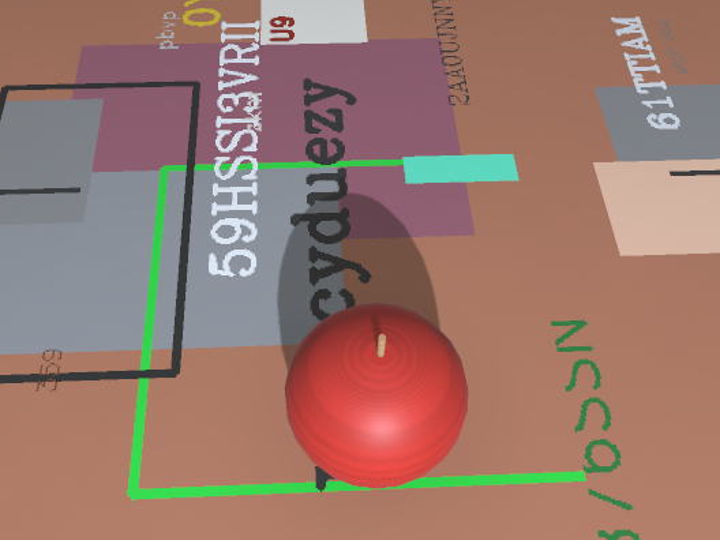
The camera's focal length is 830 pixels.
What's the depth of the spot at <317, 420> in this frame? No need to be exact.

about 27 cm

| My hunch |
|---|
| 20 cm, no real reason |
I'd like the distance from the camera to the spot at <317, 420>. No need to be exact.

about 27 cm

